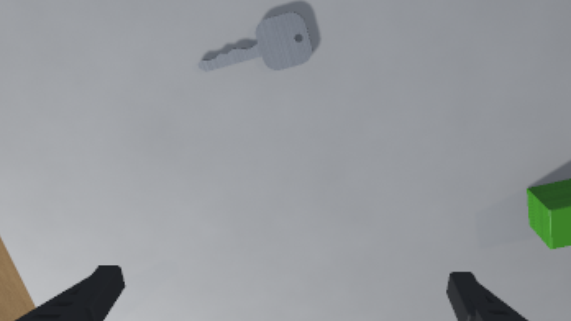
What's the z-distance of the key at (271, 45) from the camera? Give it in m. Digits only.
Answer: 0.2
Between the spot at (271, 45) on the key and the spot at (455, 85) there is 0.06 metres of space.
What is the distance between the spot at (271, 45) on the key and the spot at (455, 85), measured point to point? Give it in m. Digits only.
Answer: 0.06
